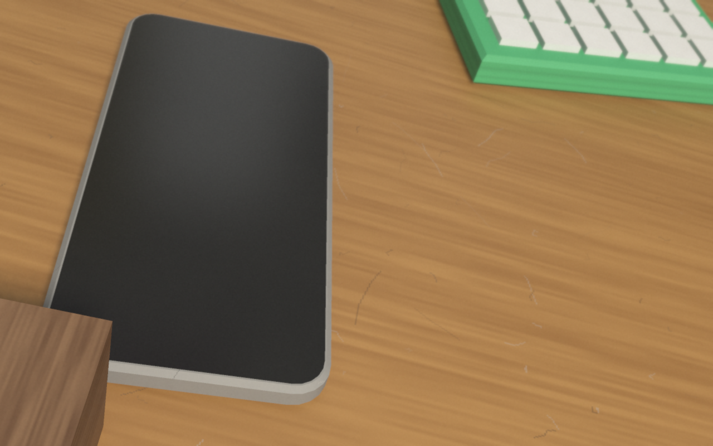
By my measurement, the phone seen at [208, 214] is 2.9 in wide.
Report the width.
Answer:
2.9 in
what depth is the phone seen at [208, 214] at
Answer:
10.2 in
